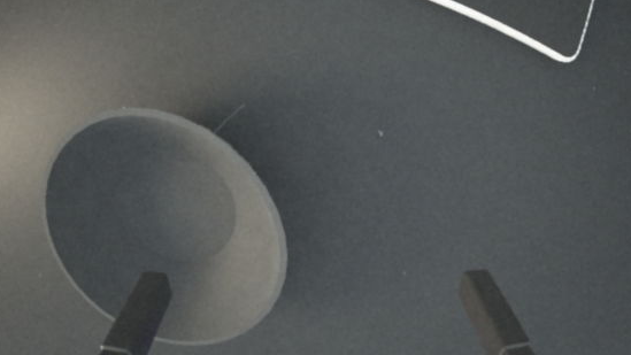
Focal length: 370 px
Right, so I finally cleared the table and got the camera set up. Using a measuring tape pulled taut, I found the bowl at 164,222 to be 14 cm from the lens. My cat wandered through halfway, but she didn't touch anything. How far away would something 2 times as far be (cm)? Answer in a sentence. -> Going by the figure you gave, it's 28 cm.
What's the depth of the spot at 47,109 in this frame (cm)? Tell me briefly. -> Depth: 12.5 cm.
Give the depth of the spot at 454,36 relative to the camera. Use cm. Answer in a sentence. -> The camera is 11.6 cm from the spot at 454,36.
